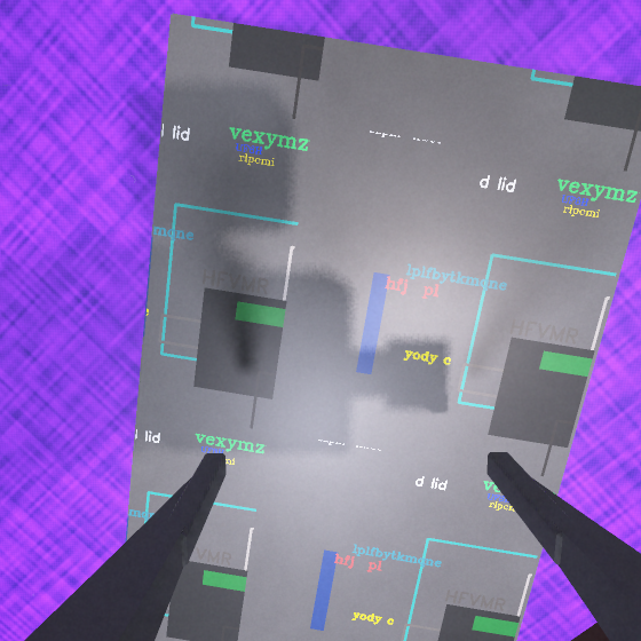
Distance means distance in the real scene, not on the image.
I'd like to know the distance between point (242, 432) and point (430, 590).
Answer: Around 10.2 centimetres.
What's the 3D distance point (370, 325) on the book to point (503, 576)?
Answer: Around 11.7 centimetres.
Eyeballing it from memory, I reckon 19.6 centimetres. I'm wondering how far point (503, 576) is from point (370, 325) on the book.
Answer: Around 11.7 centimetres.
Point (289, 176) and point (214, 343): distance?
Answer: Around 6.7 centimetres.
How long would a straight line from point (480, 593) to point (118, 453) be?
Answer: Around 16.1 centimetres.
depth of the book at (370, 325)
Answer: Around 15.6 centimetres.
